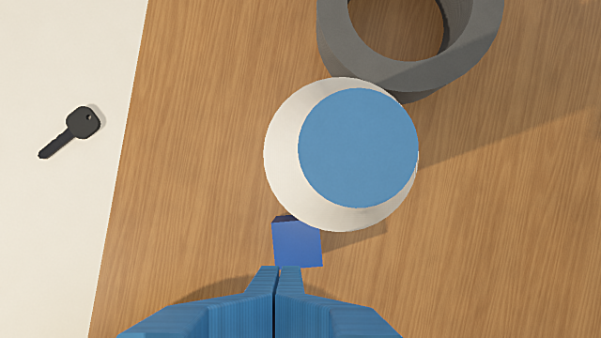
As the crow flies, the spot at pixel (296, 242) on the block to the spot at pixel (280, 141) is 12.2 centimetres.
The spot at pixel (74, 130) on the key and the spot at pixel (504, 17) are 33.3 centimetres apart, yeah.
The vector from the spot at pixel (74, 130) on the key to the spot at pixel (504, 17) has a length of 33.3 centimetres.
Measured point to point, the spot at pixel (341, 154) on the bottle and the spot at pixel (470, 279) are 22.5 centimetres apart.
